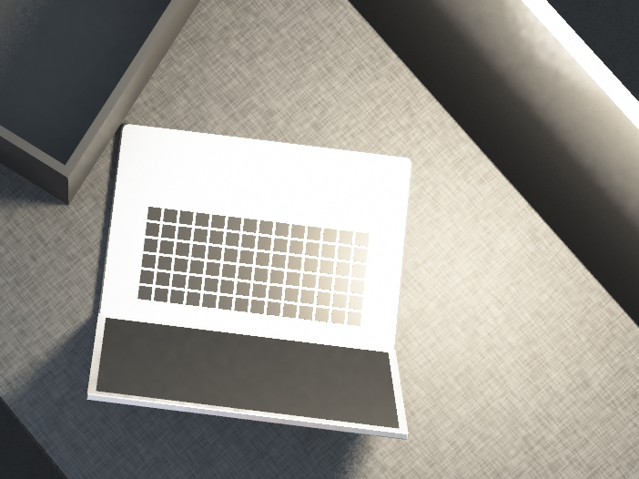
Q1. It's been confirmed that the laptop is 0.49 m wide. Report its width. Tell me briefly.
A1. 0.49 m

